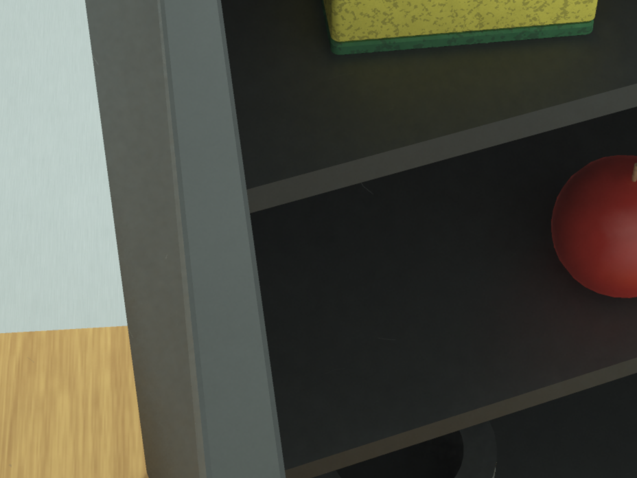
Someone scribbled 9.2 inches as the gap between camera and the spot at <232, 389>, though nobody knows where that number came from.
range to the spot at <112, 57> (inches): 26.9
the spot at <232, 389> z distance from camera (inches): 12
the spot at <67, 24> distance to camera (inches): 94.4
